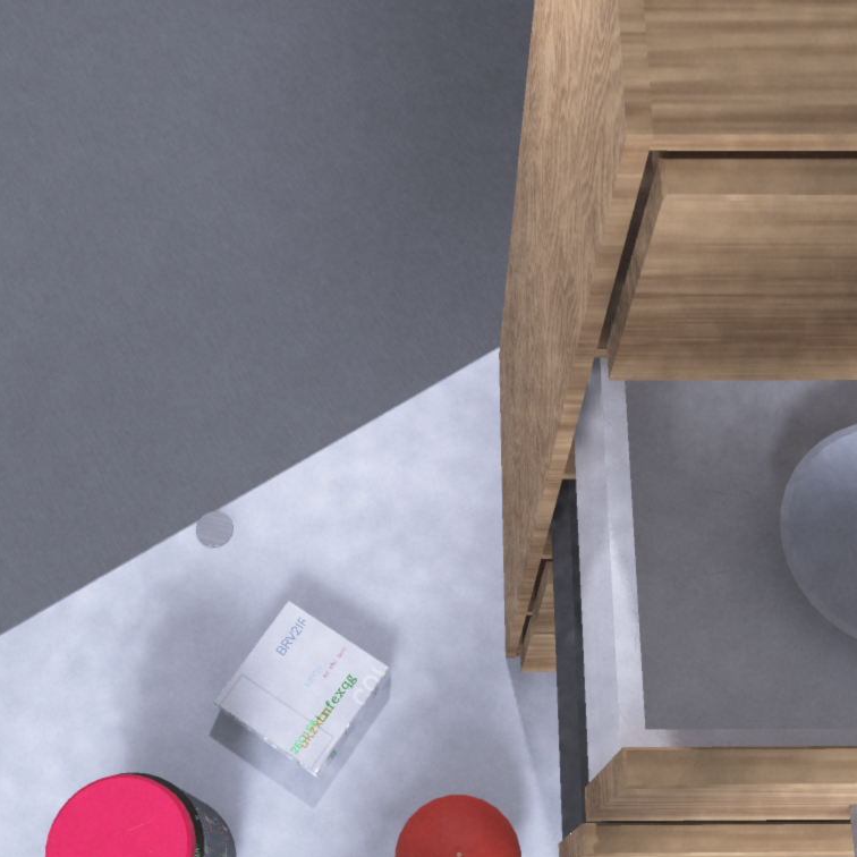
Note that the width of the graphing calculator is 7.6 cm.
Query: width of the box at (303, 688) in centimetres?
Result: 8.3
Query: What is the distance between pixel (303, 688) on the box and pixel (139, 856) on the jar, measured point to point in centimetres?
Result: 16.9
